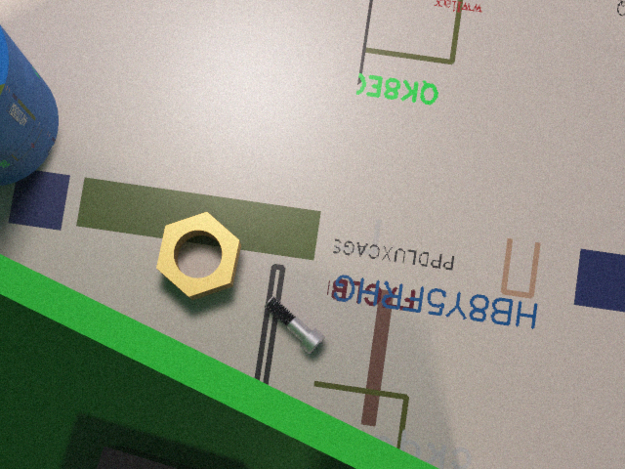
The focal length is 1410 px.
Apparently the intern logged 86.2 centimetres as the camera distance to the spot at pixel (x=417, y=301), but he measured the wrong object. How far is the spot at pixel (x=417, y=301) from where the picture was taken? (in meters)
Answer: ~0.736 metres
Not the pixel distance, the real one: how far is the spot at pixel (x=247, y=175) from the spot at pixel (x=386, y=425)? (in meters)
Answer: ~0.149 metres
